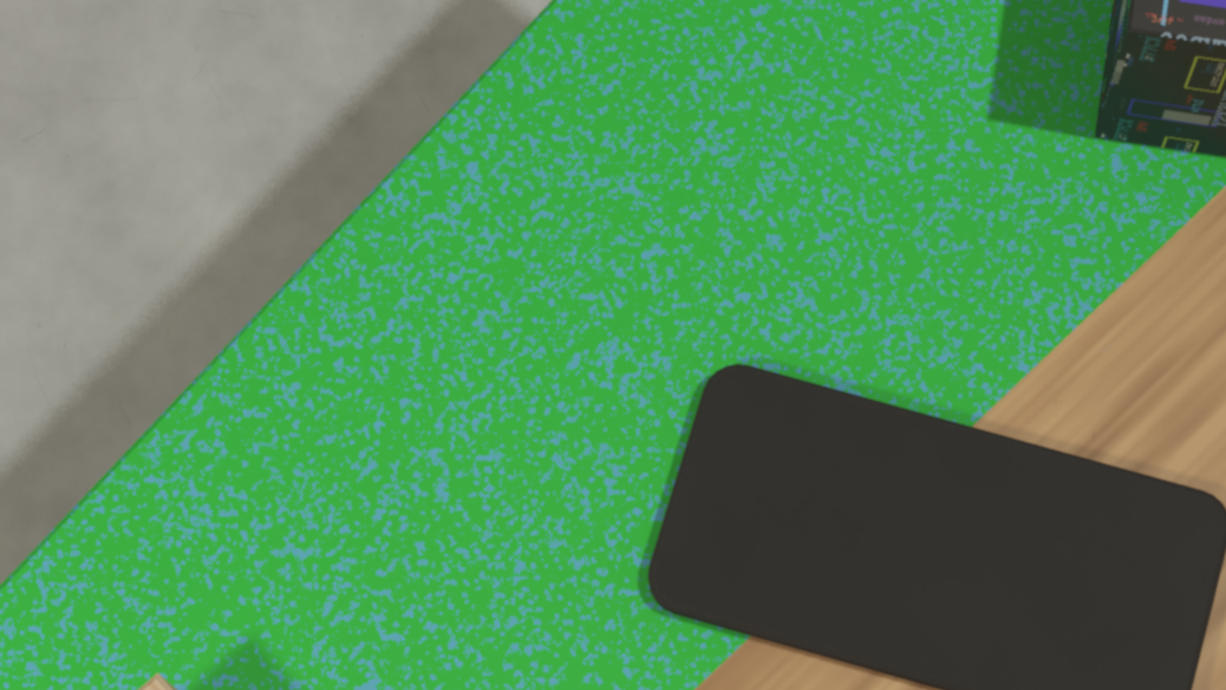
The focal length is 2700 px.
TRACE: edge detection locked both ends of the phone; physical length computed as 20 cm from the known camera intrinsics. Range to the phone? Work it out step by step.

Real size = 20.0 cm, as given
Opposite edges: (676, 478), (1207, 628)
Size in the image = sqrt((1207 - 676)**2 + (628 - 478)**2) = 552 px
Distance = focal length * real size / size in the image = 2700 * 20.0 / 552 = 97.8 cm
